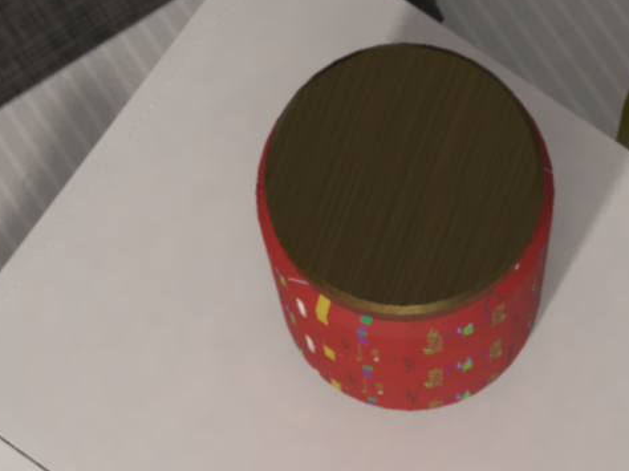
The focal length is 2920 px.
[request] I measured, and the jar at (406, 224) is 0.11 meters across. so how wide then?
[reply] 0.11 meters
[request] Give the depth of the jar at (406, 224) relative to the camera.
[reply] The camera is 1.068 meters from the jar at (406, 224).
